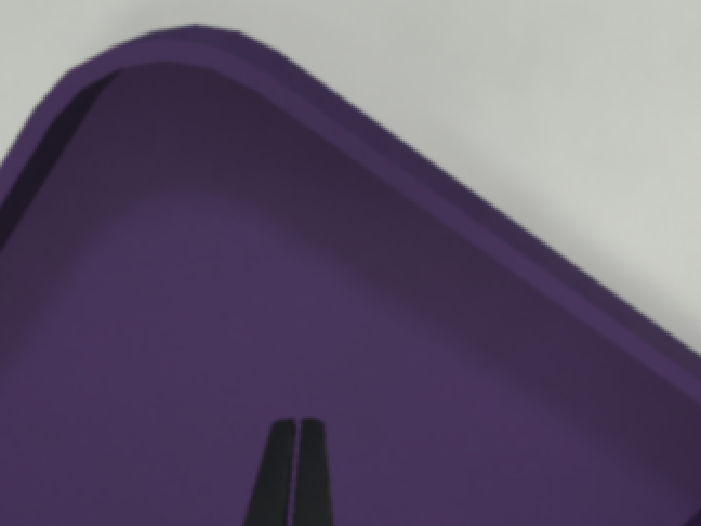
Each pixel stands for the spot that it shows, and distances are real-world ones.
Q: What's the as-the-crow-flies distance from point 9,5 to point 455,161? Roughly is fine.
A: 0.13 m
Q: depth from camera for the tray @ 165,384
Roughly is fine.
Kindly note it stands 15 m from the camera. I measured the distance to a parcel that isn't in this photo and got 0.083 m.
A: Roughly 0.24 m. The 15 m figure must have the wrong number or unit.
